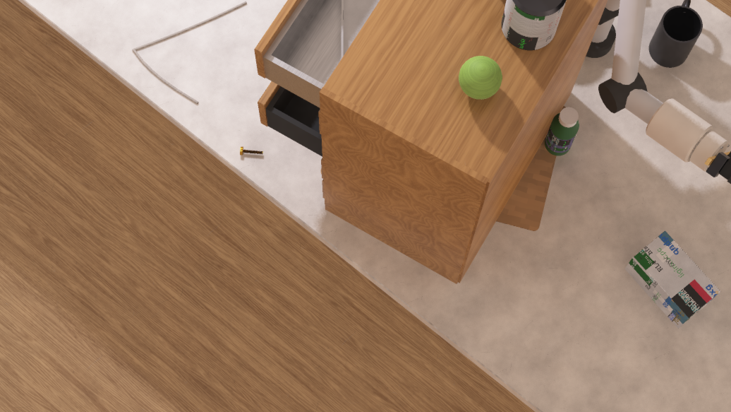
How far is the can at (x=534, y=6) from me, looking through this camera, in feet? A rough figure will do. about 6 ft
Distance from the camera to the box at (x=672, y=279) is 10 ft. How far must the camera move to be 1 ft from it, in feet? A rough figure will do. 9 ft
